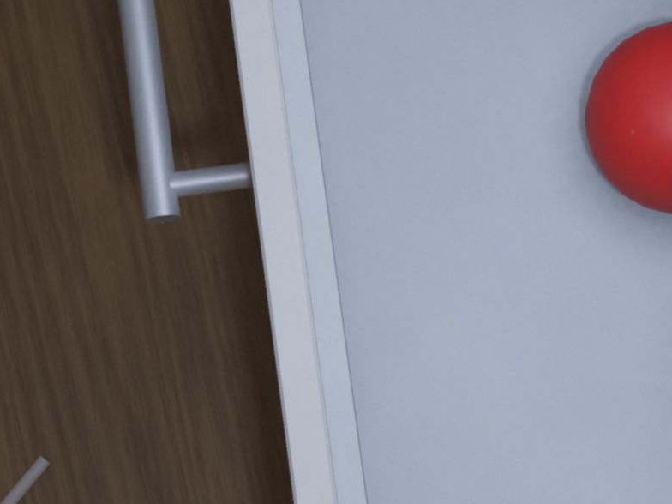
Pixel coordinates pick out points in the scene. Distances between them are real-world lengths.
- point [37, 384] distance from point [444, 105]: 37cm
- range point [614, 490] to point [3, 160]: 44cm
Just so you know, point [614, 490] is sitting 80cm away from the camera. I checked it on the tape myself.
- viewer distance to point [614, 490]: 80cm
